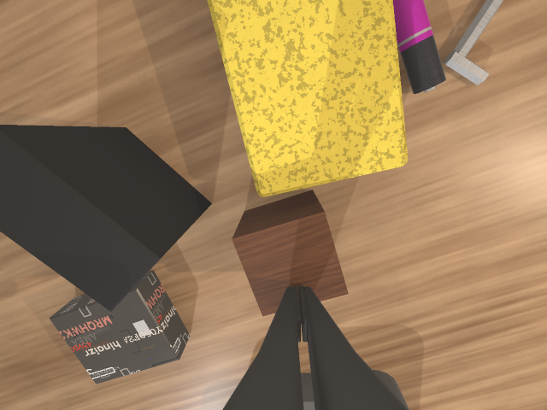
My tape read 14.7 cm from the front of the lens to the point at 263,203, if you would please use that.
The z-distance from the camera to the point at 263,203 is 14.7 cm.
